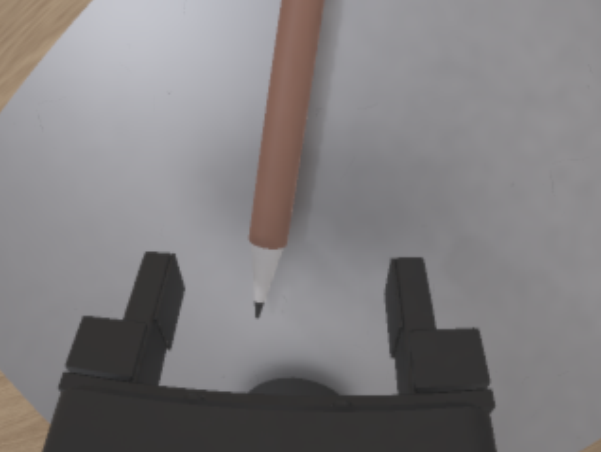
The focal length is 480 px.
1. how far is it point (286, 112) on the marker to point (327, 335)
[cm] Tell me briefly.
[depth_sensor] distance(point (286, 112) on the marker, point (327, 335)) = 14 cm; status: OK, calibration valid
Point (286, 112) on the marker and point (327, 335) are 14 cm apart.
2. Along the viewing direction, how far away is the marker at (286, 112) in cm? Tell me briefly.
The marker at (286, 112) sits 22.9 cm from the camera.
